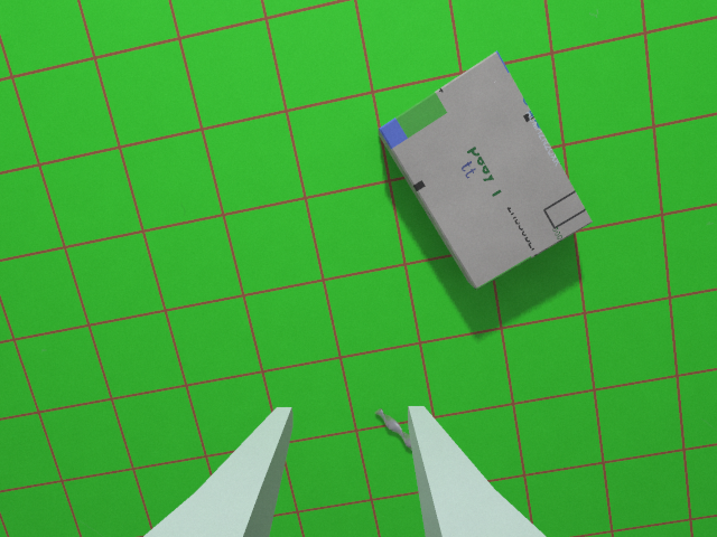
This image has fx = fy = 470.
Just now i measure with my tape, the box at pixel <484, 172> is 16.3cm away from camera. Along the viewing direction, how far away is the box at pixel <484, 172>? Depth: 16.3cm.
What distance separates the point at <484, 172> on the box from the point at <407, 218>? It comes to 3.5cm.
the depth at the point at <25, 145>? The camera is 18.4cm from the point at <25, 145>.
